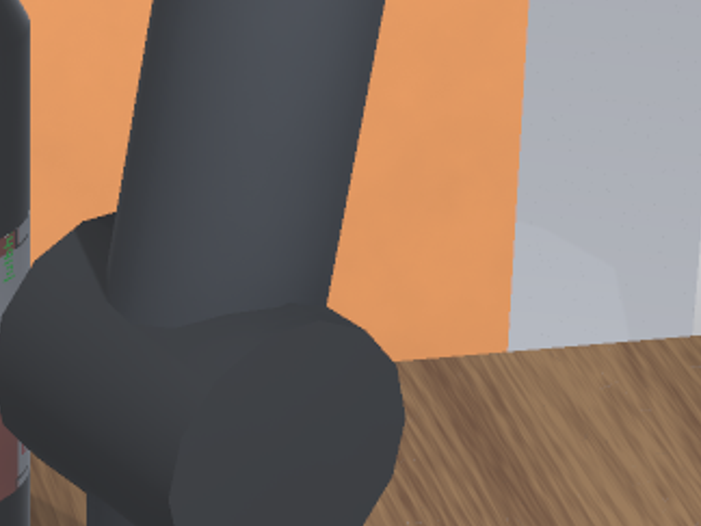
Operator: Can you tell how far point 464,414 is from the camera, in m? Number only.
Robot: 1.66
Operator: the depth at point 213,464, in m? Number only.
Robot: 1.23
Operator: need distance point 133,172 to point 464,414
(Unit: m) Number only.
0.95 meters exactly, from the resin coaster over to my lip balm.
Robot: 0.44
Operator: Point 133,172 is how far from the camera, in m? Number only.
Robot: 1.25
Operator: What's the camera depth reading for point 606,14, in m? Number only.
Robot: 4.47
